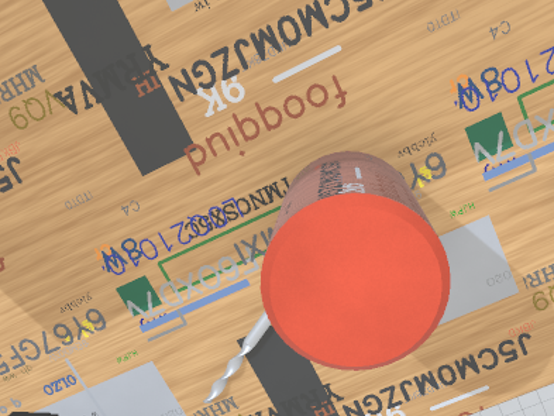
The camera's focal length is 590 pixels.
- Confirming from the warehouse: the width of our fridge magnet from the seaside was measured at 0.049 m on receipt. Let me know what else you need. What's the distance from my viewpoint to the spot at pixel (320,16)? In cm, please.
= 30.6
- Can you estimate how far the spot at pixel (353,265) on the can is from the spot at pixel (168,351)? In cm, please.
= 18.1
